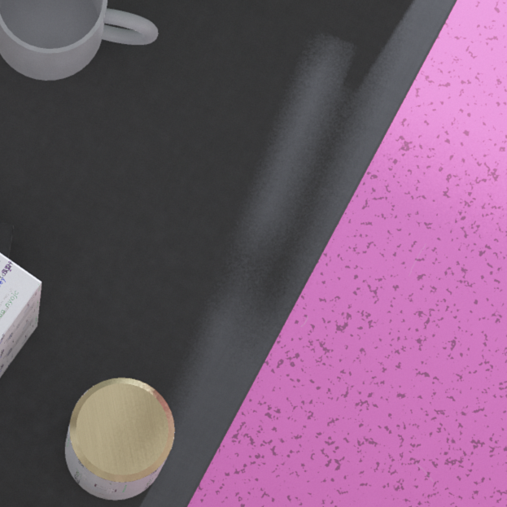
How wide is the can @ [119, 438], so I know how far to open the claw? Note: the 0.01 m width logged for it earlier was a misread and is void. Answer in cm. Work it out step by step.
Depth: about 192.1 cm
Opposite edges: (71, 415), (164, 462)
Apparent span = sqrt((164 - 71)^2 + (462 - 415)^2) = 104 px
Focal length: about 3060 px
True span = depth * apparent span / focal length = 192.1 * 104 / 3060 = 6.5 cm
